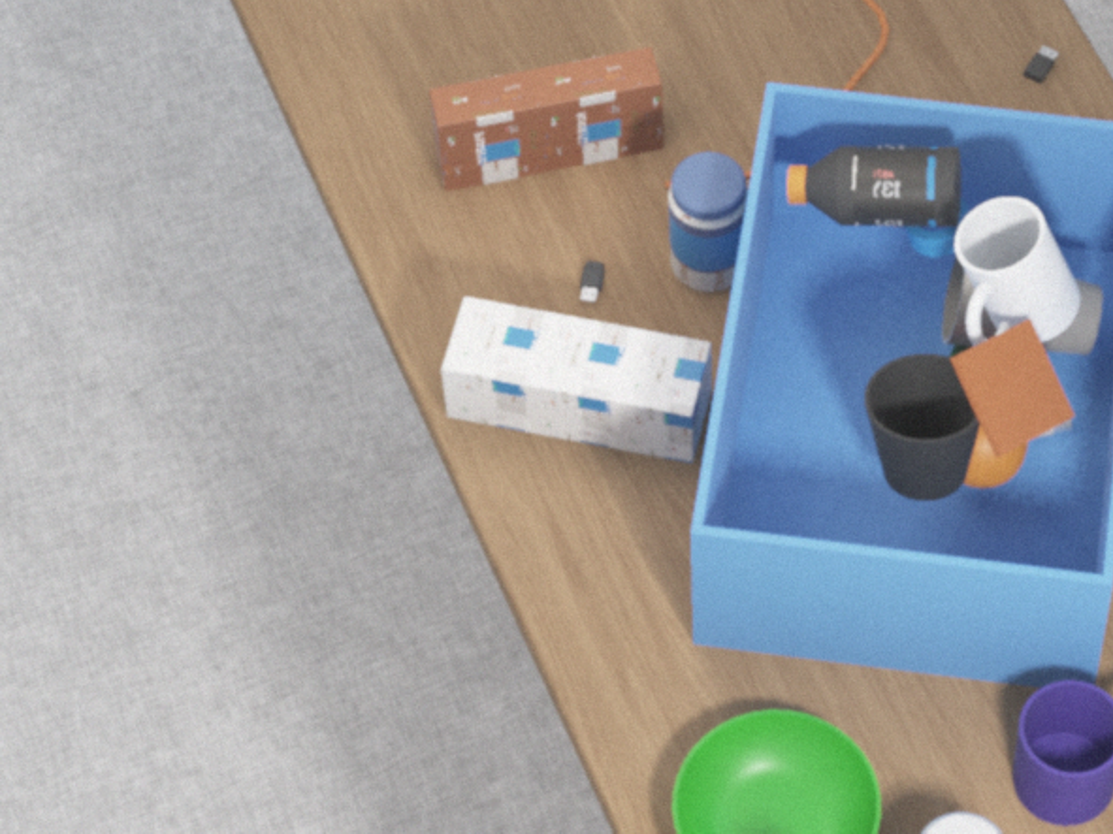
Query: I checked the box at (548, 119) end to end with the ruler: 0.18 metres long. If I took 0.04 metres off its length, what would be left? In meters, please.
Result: 0.14 metres.
